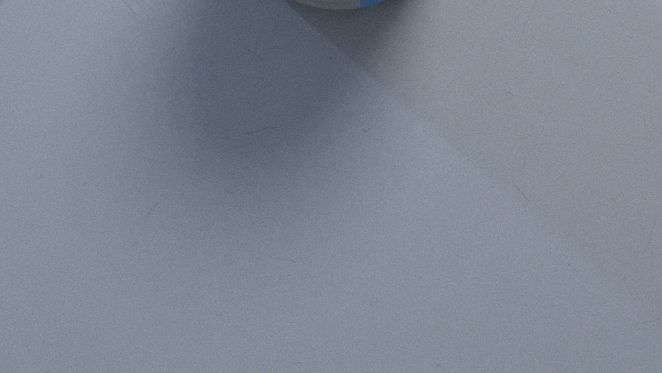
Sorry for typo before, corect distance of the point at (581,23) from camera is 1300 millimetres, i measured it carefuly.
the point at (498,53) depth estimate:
1298 millimetres
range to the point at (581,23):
1300 millimetres
